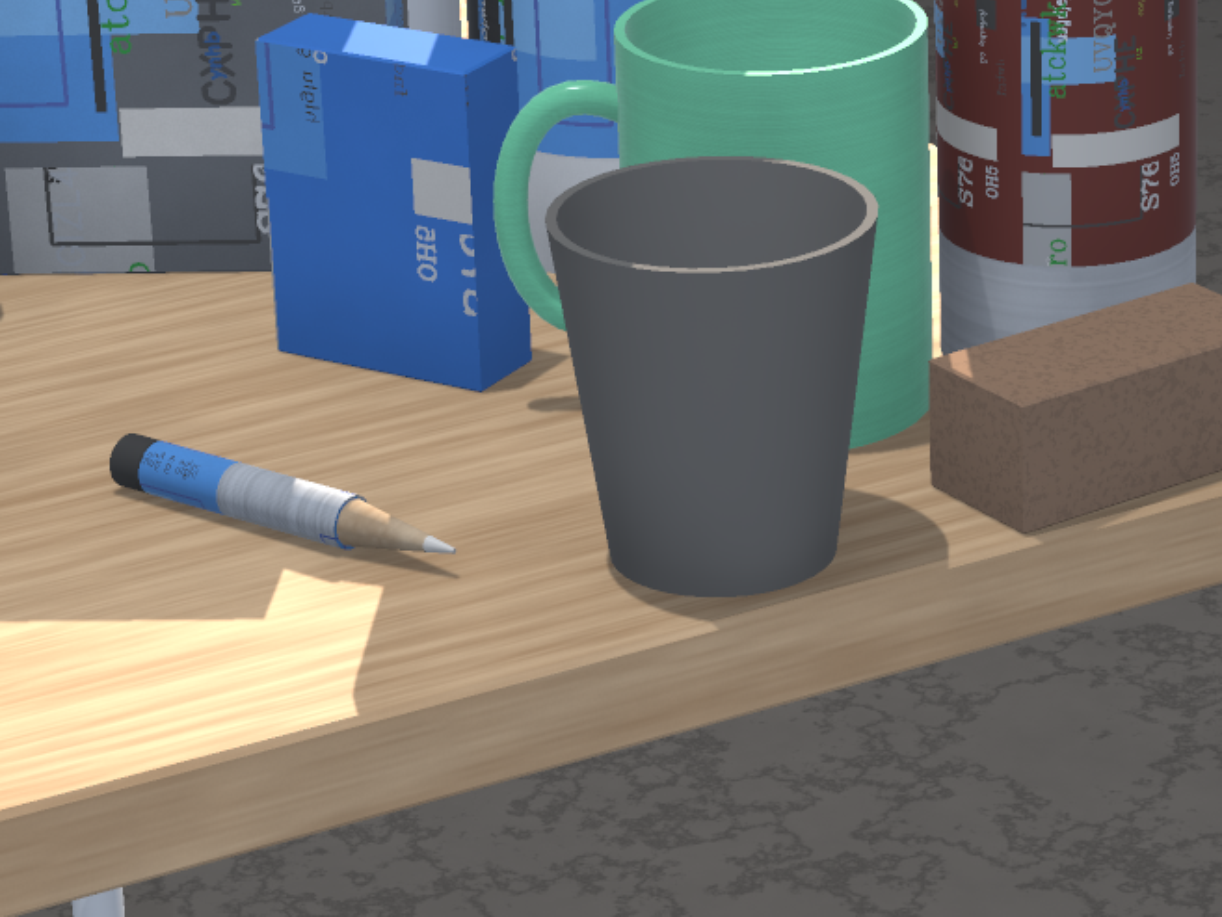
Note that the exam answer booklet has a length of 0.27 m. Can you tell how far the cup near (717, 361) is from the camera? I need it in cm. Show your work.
Physical size: about 12.2 cm
Edges: (711, 157), (711, 596)
Size in pixels = 596 - 157 = 439 px
Focal length: about 4860 px
Depth = focal length * physical size / size in pixels = 4860 * 12.2 / 439 = 135.1 cm
